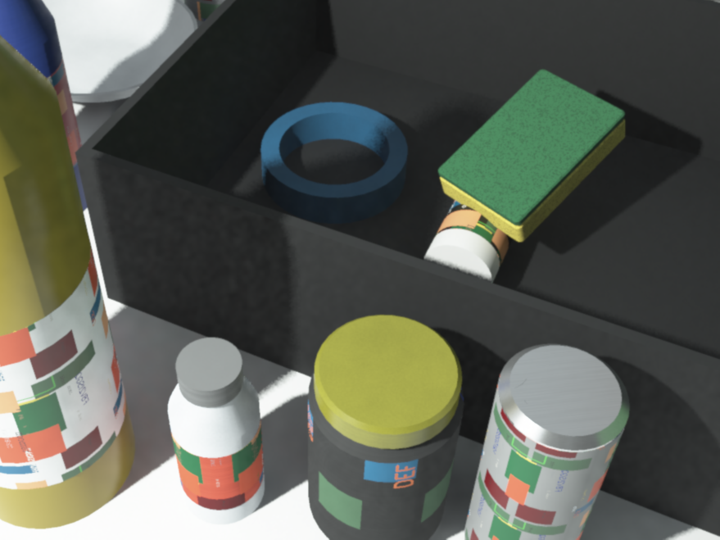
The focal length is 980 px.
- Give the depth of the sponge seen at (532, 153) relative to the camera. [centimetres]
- 58.9 cm.
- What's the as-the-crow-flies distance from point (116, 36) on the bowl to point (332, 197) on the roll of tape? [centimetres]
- 28 cm.
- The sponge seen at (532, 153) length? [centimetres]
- 10.2 cm.
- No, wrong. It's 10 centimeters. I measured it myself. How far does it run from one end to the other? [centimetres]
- 10 cm.
